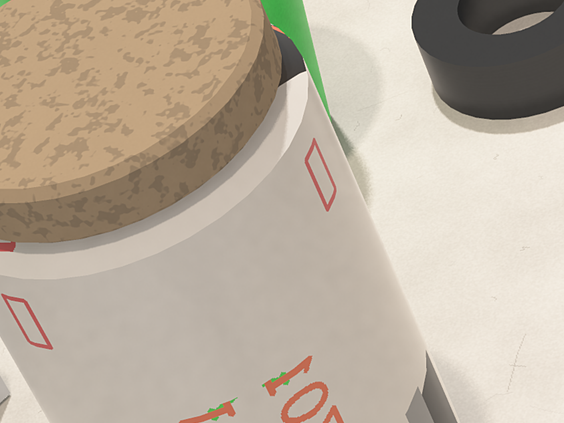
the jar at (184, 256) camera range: 20.8 inches
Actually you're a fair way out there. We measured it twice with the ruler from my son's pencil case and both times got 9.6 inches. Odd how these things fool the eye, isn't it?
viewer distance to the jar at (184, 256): 9.6 inches
